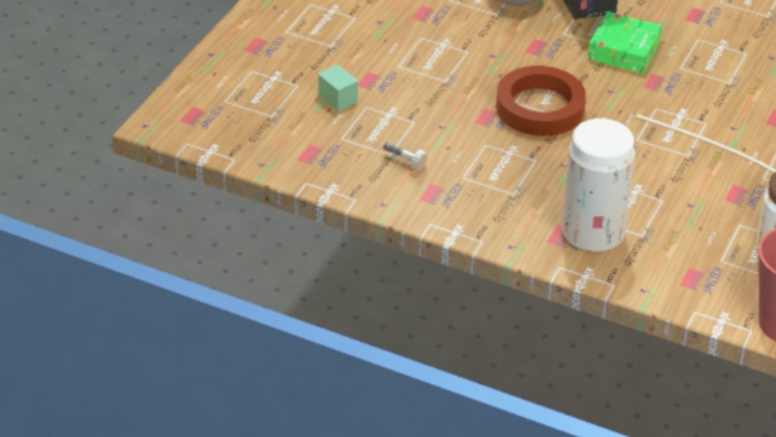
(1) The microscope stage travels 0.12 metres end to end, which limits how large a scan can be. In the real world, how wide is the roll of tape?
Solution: Probably around 0.11 metres.
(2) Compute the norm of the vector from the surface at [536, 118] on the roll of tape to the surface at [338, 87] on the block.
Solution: Estimated: 0.24 metres.
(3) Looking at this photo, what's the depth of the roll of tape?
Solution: Maybe 2.5 metres.
